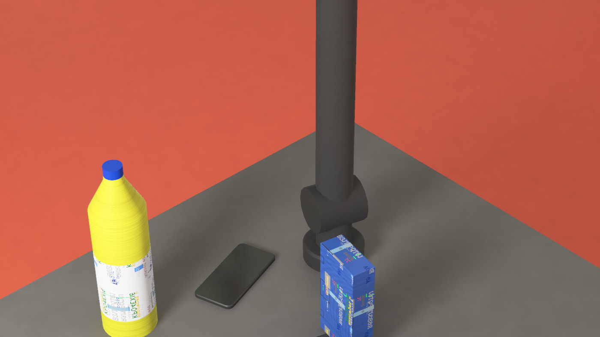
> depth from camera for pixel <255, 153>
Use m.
3.53 m
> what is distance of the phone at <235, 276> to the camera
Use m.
2.2 m
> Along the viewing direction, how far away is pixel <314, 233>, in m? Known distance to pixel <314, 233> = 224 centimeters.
2.24 m
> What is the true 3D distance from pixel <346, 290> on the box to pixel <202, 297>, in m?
0.29 m
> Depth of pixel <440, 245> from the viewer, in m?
2.27 m
